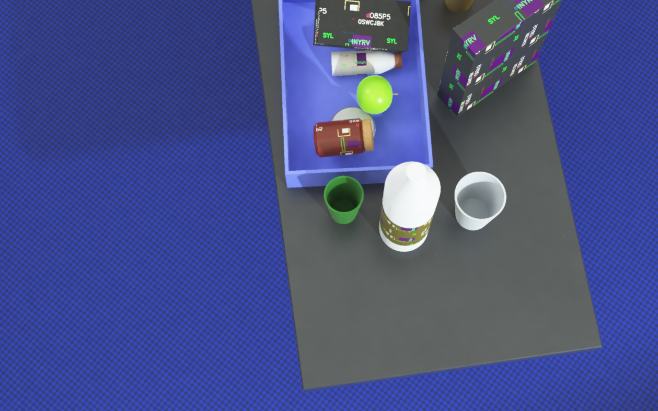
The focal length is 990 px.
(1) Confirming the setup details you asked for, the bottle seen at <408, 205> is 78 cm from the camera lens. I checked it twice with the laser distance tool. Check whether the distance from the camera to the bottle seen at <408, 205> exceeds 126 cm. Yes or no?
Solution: No
